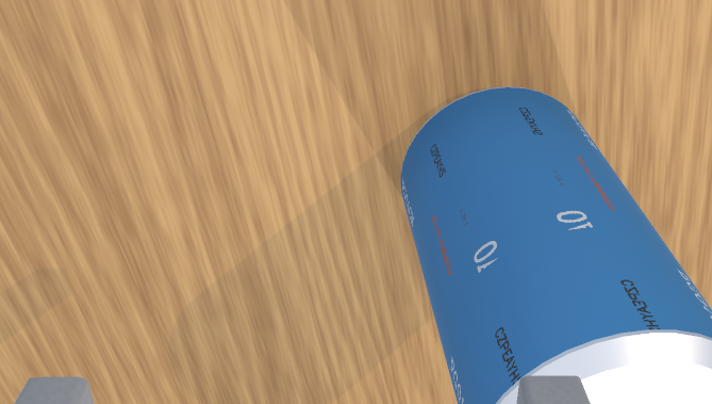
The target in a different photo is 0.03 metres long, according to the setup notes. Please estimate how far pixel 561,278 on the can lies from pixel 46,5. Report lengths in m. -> Somewhere around 0.16 metres.
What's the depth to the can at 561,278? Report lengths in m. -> I'd say 0.18 metres.
